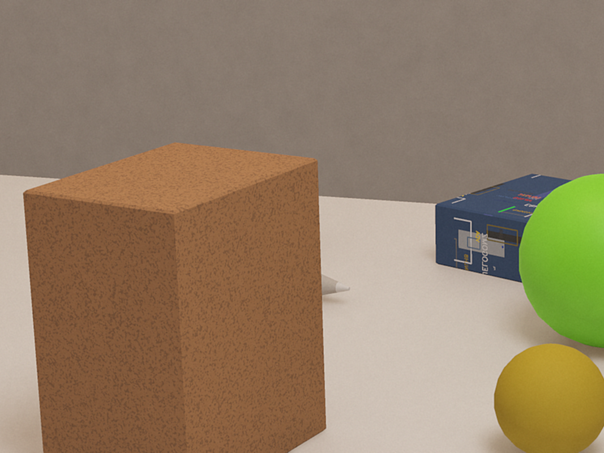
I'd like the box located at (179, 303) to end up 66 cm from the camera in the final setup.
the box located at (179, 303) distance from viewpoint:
50.8 cm
